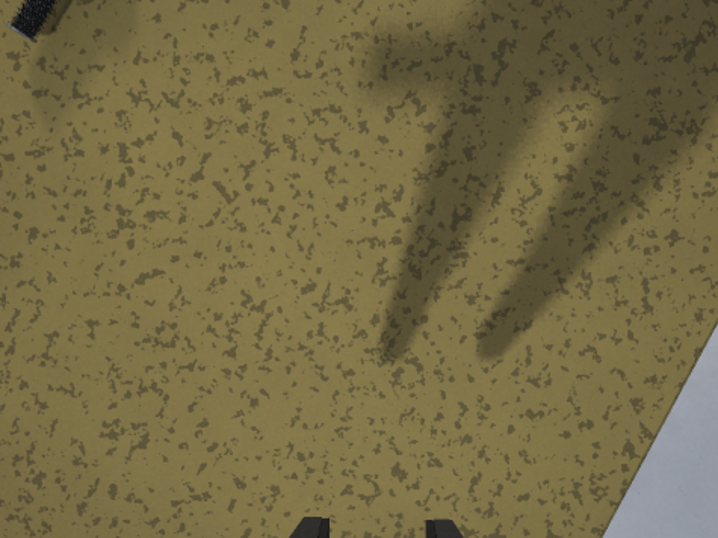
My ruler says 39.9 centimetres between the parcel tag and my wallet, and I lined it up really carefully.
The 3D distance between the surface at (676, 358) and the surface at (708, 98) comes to 7 centimetres.
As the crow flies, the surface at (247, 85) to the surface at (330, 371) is 7.9 centimetres.
